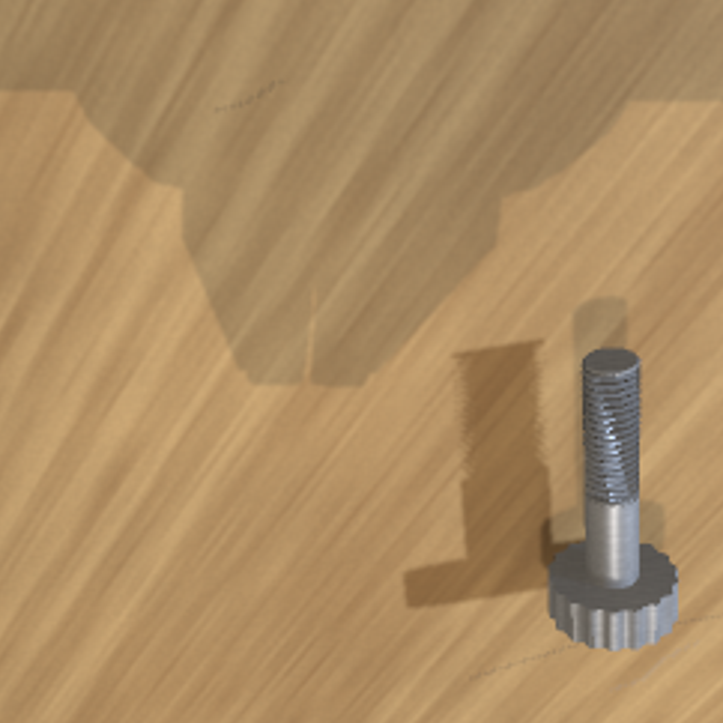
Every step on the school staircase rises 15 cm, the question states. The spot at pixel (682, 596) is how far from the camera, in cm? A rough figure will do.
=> 16
